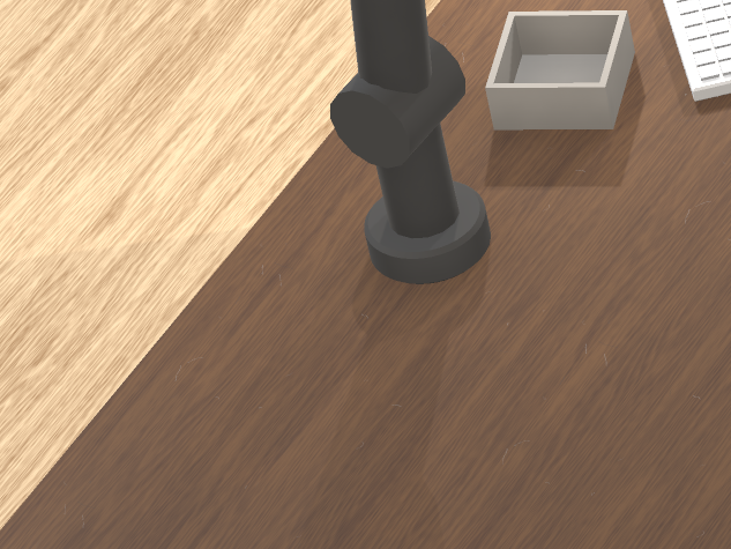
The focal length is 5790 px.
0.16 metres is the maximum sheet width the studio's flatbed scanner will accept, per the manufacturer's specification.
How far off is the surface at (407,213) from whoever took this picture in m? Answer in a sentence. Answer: I'd say 4.77 metres.
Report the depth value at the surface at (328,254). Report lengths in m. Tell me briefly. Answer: Depth: 4.85 metres.
